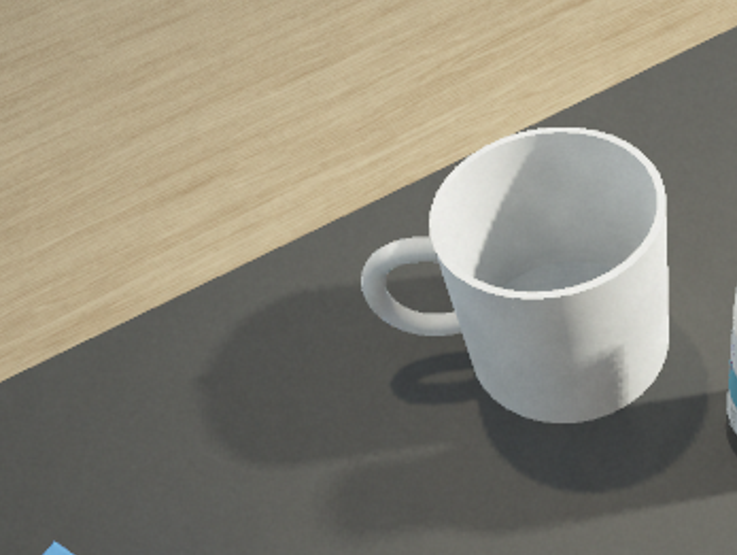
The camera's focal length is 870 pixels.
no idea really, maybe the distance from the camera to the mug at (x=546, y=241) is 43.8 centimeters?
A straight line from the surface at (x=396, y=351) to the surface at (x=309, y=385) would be 4.3 centimeters long.
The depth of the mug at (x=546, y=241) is 39.7 centimeters.
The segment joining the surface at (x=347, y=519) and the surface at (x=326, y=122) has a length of 153.8 centimeters.
